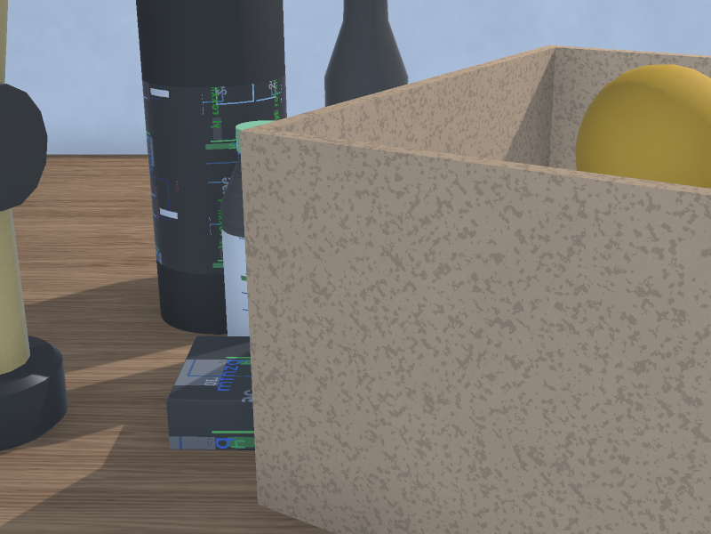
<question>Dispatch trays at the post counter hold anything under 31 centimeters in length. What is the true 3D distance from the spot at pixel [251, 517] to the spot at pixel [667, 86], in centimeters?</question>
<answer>Around 27.6 centimeters.</answer>
